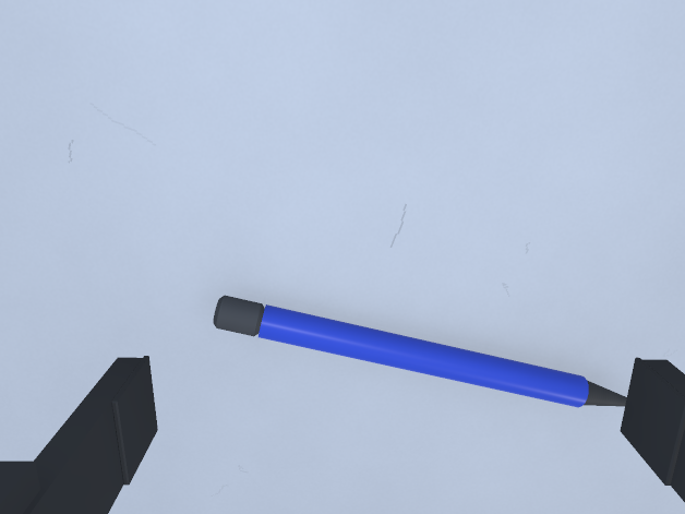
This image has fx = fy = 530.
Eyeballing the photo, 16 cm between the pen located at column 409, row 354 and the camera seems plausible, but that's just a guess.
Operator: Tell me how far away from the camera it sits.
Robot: Roughly 12.5 cm.
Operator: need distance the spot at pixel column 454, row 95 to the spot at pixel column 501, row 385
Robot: About 6.9 cm, straight-line.
